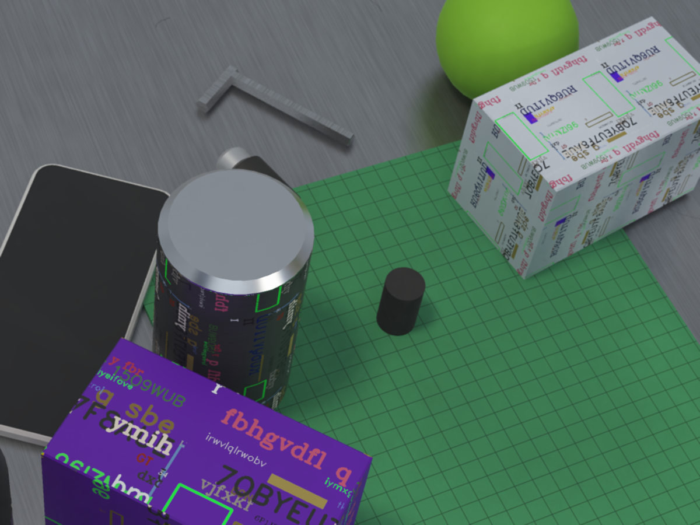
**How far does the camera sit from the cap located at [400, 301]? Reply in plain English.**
Roughly 0.778 m from the viewpoint.

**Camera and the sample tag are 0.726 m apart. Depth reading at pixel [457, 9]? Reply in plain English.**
Somewhere near 0.863 m.

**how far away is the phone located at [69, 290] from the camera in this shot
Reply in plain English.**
The camera is 0.788 m from the phone located at [69, 290].

